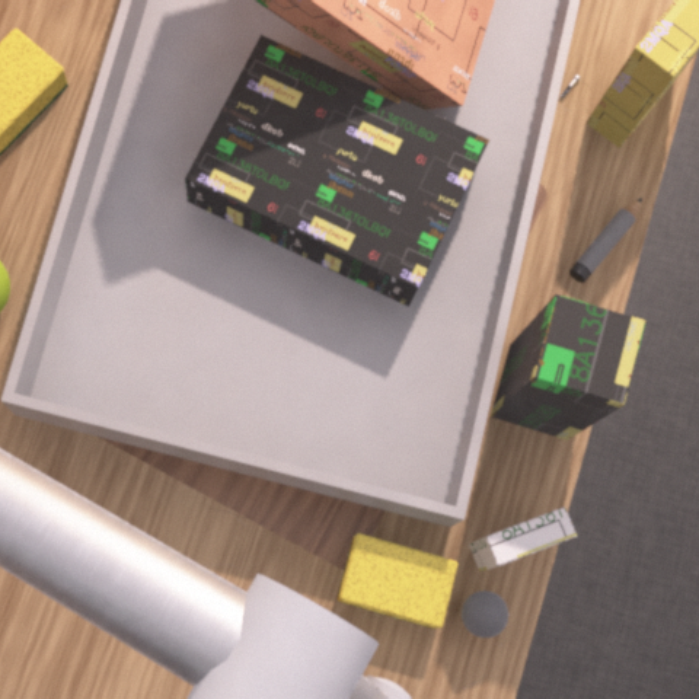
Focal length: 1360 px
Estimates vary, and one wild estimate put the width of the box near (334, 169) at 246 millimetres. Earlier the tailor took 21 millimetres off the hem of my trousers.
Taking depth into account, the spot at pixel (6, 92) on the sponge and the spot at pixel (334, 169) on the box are 309 millimetres apart.
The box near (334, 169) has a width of 225 millimetres.
